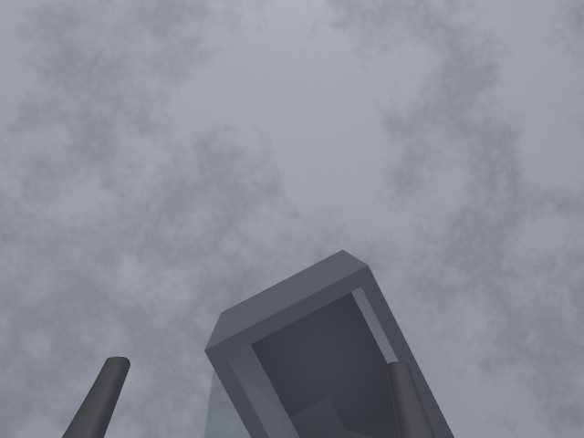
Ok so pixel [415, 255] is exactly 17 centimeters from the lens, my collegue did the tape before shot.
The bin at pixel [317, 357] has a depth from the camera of 17 centimeters.
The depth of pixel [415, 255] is 17 centimeters.
